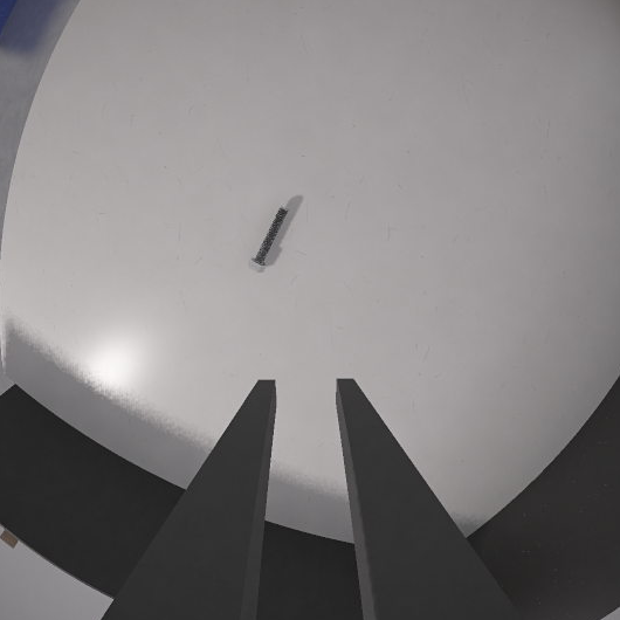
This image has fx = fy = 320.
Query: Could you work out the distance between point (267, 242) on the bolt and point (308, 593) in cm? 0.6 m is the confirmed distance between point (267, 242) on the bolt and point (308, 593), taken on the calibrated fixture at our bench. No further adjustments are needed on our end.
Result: Measured point to point, point (267, 242) on the bolt and point (308, 593) are 60 cm apart.
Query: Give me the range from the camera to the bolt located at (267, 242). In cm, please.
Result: The distance between the lens and the bolt located at (267, 242) is 30.9 cm.
